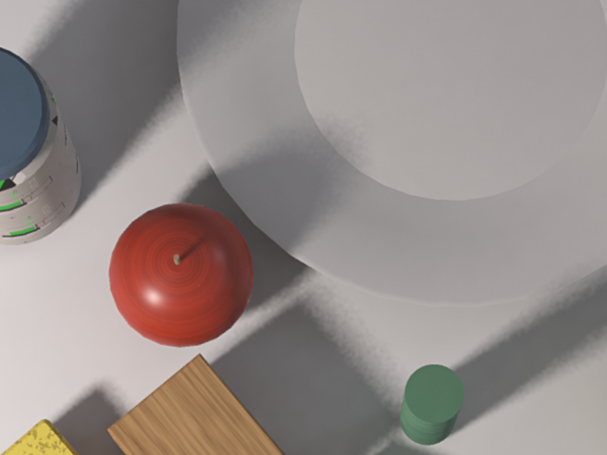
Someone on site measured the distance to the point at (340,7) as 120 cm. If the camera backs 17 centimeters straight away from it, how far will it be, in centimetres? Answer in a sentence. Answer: That comes to 137 centimeters.
